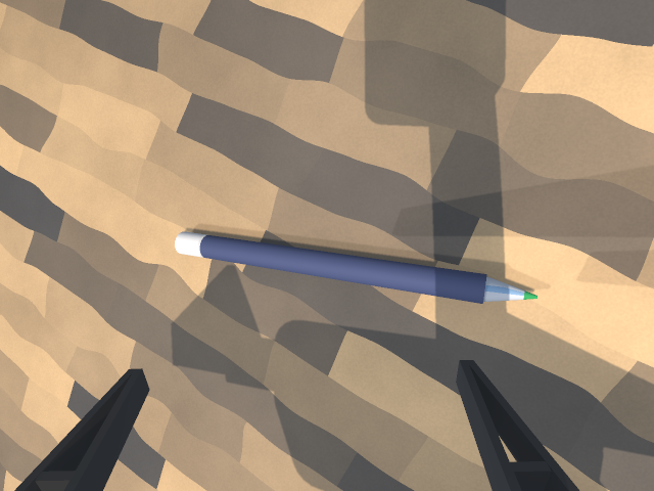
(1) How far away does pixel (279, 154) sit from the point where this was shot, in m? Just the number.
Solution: 0.16
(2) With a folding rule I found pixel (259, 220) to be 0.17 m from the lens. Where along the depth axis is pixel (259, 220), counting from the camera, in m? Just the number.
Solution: 0.17
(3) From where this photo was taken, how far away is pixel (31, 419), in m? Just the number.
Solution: 0.23
